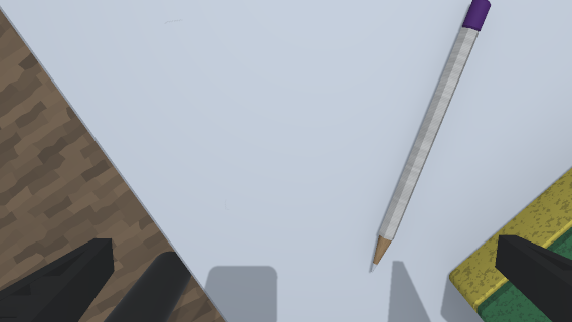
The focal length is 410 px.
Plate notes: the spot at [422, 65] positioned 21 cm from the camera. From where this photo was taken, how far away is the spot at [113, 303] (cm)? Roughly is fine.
101
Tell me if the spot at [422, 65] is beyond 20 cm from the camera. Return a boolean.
true
